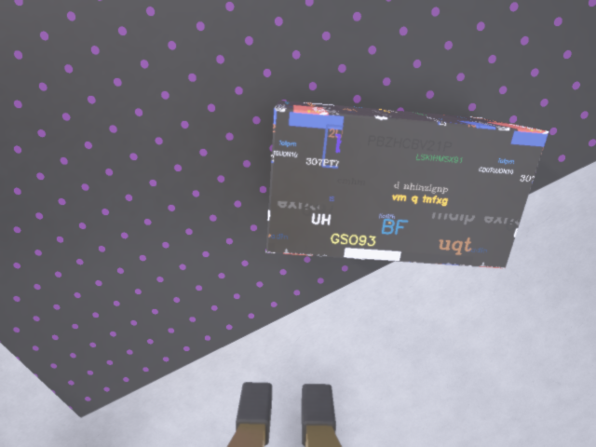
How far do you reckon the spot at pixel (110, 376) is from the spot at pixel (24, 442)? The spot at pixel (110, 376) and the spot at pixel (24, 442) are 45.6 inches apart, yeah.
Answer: 45.6 inches.
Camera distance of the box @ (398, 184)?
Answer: 5 inches.
